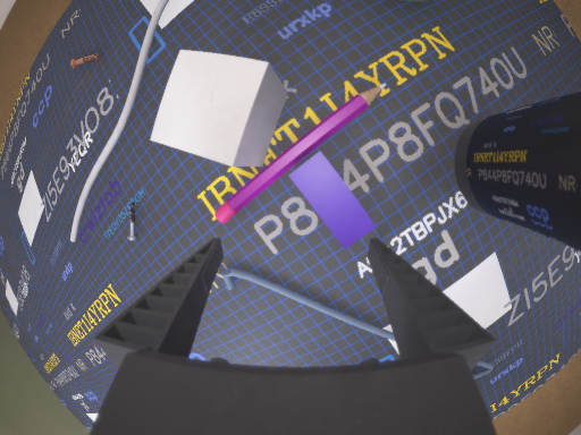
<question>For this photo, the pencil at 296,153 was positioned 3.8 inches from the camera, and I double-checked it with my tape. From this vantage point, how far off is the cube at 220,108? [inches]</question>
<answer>~2.8 inches</answer>
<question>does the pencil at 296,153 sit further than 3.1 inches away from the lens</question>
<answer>yes</answer>
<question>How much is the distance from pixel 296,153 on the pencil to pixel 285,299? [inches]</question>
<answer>~2.7 inches</answer>
